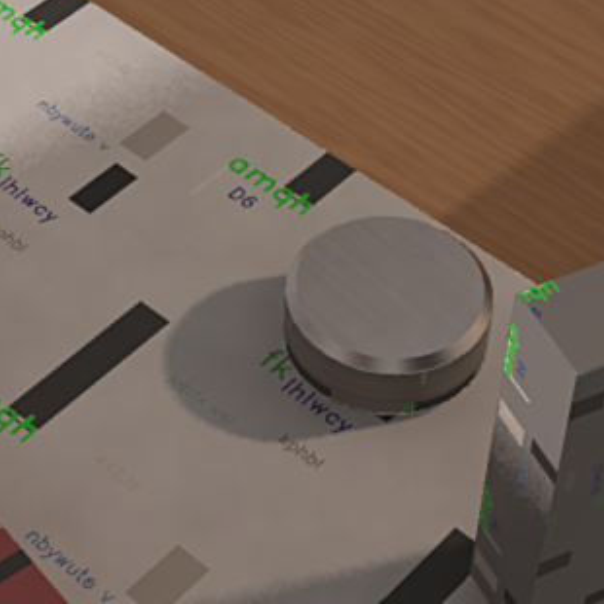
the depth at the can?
~850 millimetres
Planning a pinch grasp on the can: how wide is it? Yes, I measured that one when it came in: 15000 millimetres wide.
It looks closer to 83 millimetres, so I'd double-check that 15000 millimetres.
